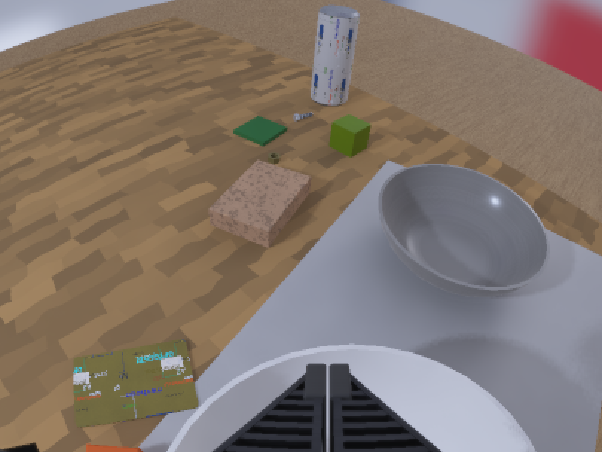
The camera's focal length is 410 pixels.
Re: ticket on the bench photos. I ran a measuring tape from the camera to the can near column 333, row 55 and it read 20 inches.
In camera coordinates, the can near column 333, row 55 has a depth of 20 inches.
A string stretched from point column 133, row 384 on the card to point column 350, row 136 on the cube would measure 13 inches.
